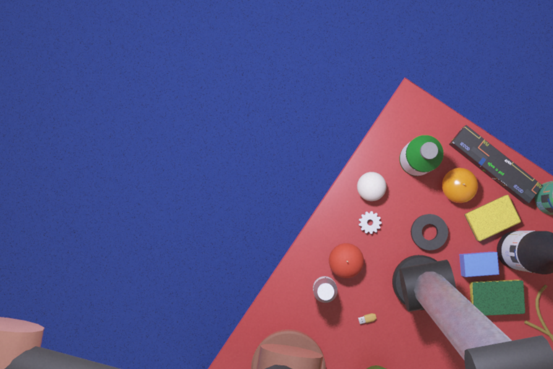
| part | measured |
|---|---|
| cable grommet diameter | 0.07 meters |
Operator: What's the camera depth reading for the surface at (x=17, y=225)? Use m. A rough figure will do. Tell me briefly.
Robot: That's 2.2 meters.
